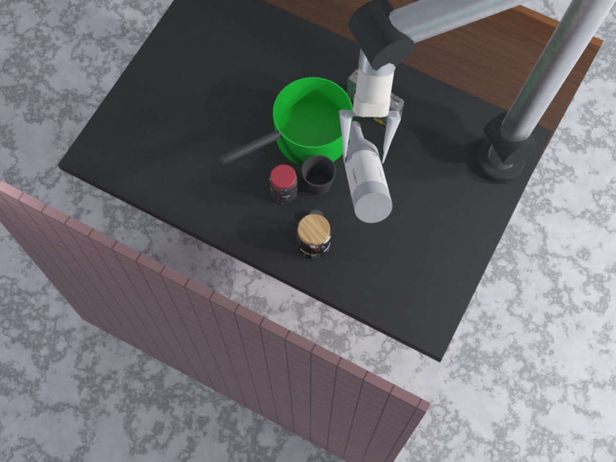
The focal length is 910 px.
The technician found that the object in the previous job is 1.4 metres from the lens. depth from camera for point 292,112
2.4 metres
